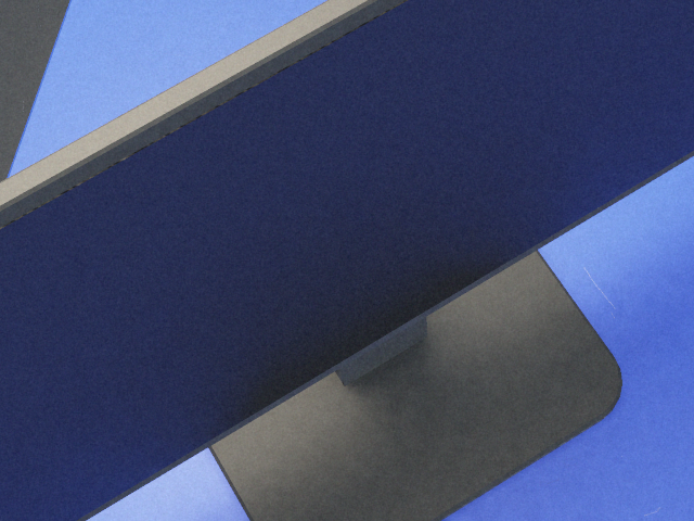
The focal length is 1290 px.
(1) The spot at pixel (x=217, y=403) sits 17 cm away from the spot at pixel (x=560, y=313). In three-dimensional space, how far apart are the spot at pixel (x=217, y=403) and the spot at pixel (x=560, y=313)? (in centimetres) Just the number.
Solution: 17
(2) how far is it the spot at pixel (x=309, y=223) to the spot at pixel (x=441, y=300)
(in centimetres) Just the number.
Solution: 13.9
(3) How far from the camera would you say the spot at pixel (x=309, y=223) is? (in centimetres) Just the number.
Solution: 35.3
